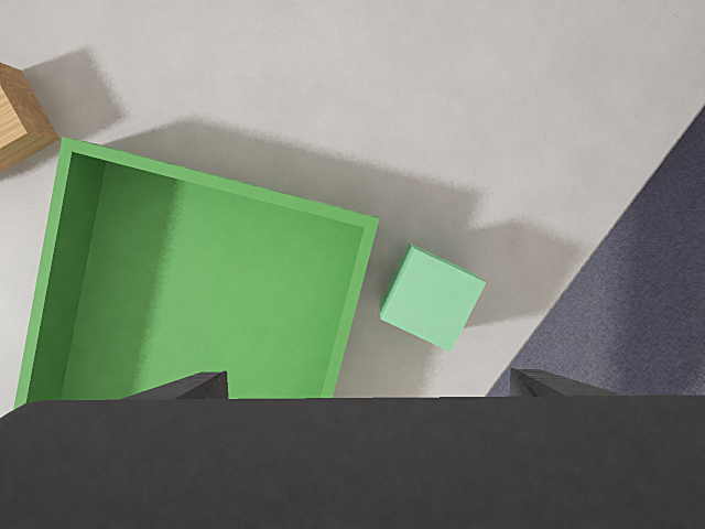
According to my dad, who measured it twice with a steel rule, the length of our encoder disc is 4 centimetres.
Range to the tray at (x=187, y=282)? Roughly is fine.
~36 centimetres
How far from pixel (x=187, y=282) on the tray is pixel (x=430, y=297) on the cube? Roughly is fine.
~17 centimetres
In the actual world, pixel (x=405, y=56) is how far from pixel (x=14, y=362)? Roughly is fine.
~35 centimetres
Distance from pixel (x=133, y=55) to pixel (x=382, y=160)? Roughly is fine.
~18 centimetres
